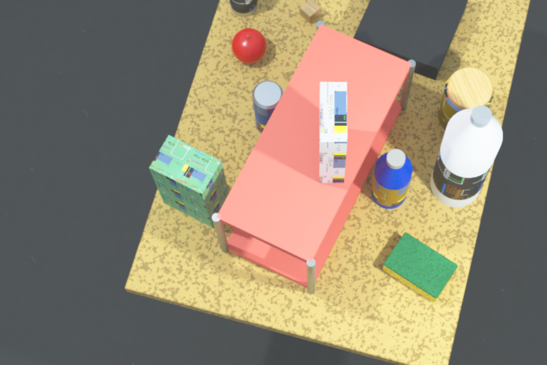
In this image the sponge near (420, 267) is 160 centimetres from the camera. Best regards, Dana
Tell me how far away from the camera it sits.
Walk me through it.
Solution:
Depth = 160.0 cm (your figure)
Answer: 160.0 cm
